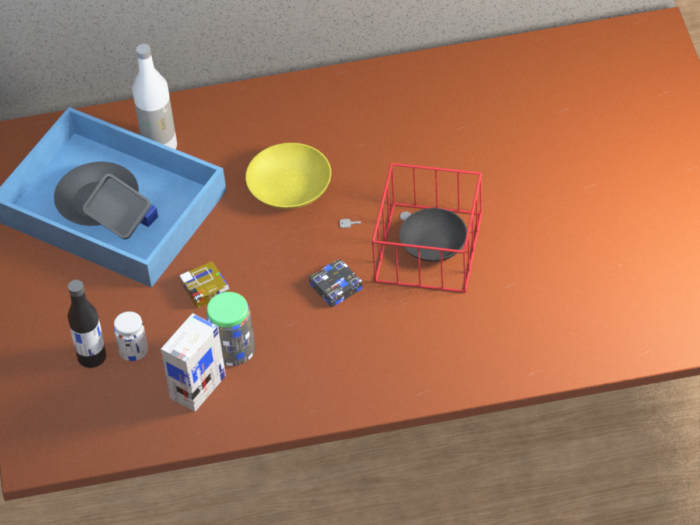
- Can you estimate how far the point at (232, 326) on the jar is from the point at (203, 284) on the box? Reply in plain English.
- The point at (203, 284) on the box and the point at (232, 326) on the jar are 0.23 metres apart.
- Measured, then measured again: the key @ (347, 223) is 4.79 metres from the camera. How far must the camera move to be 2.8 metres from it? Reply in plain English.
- Going by the figure you gave, it's 1.99 metres.
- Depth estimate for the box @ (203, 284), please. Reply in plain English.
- The distance from the camera to the box @ (203, 284) is 4.67 metres.
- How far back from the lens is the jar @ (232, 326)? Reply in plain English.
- The jar @ (232, 326) has a depth from the camera of 4.48 metres.
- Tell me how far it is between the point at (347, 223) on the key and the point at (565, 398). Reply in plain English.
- As the crow flies, the point at (347, 223) on the key to the point at (565, 398) is 0.63 metres.
